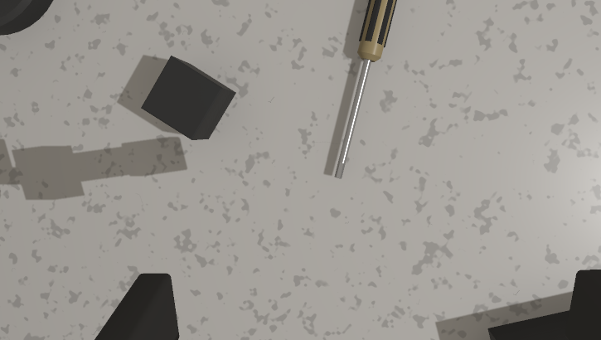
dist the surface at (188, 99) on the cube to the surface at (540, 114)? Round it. In the real scene, the surface at (188, 99) on the cube and the surface at (540, 114) are separated by 22 cm, point to point.
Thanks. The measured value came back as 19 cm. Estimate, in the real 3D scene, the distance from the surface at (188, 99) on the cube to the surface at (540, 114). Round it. In the real scene, the surface at (188, 99) on the cube and the surface at (540, 114) are separated by 19 cm, point to point.
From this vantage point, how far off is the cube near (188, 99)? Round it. The range from the camera to the cube near (188, 99) is 24 cm.
